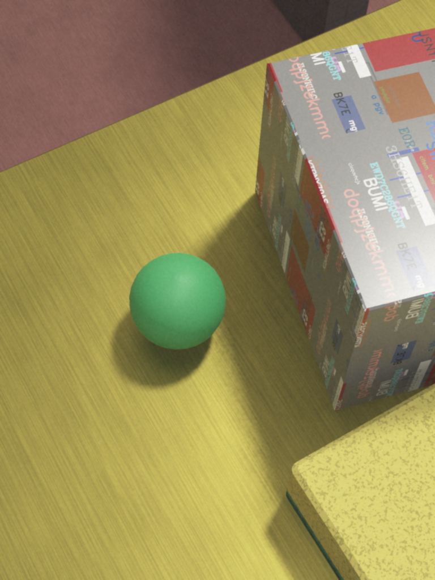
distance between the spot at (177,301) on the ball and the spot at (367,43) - 125 millimetres
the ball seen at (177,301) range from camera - 427 millimetres
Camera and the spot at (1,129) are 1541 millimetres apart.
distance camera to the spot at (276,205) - 460 millimetres
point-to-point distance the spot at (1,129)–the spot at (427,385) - 1190 millimetres
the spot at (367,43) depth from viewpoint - 423 millimetres
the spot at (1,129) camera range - 1541 millimetres
